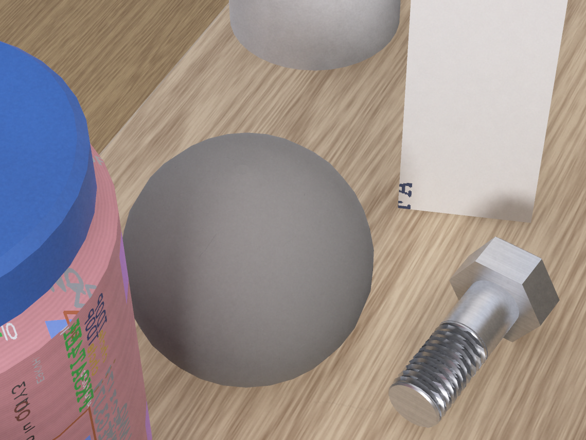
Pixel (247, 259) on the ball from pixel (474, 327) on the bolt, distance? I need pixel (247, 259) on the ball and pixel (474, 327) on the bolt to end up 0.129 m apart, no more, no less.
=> approx. 0.071 m
